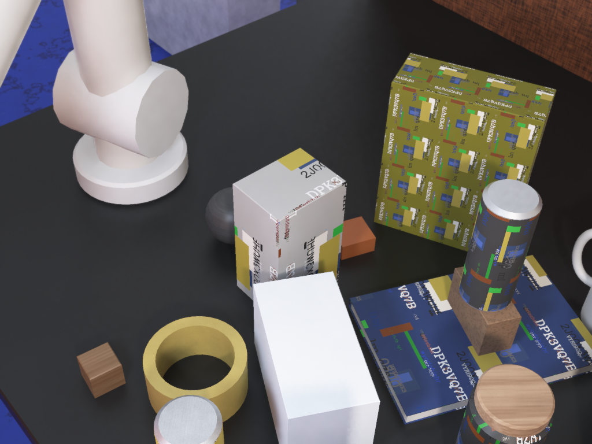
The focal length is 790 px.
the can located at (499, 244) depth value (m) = 0.709
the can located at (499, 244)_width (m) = 0.051
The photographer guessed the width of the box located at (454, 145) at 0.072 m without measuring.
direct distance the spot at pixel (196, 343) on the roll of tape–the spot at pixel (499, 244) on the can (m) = 0.317
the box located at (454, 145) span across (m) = 0.161
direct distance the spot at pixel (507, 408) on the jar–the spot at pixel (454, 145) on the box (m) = 0.316
